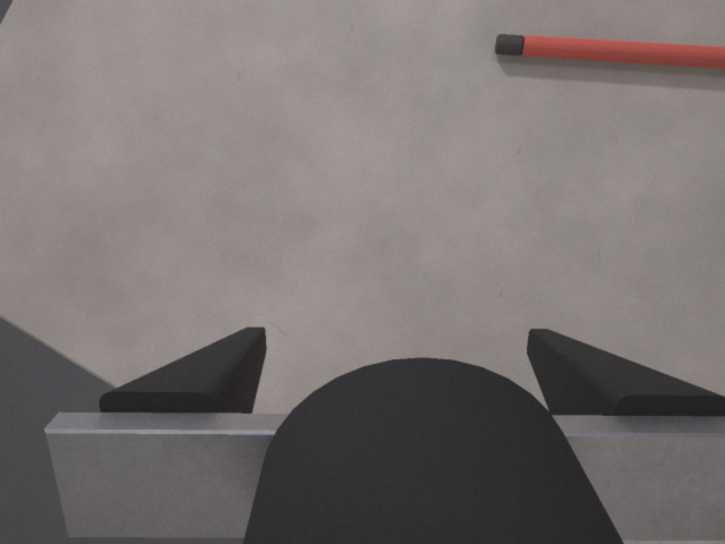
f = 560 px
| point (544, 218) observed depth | 25.3 cm |
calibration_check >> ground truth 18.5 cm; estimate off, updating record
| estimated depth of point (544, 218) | 18.5 cm |
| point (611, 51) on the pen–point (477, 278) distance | 8.4 cm |
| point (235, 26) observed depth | 20.4 cm |
